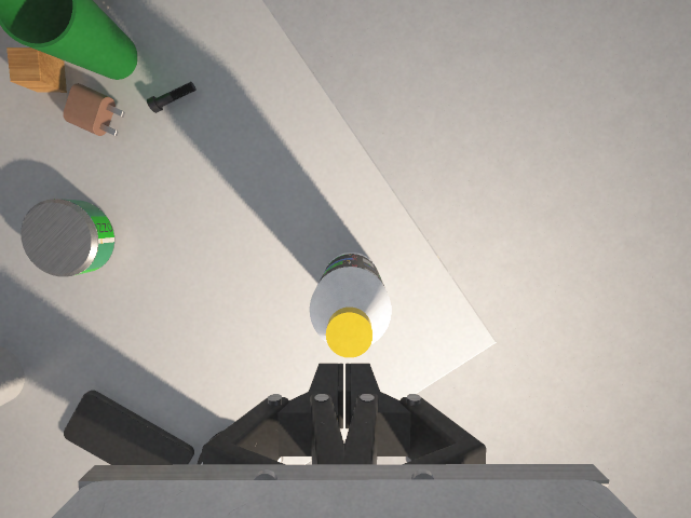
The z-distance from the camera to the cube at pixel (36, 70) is 35 centimeters.
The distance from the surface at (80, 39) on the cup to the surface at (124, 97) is 8.8 centimeters.
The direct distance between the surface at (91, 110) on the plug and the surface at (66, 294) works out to 21.6 centimeters.
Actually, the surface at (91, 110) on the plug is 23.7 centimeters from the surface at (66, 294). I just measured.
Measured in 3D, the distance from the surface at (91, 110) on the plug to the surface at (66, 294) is 23.7 centimeters.
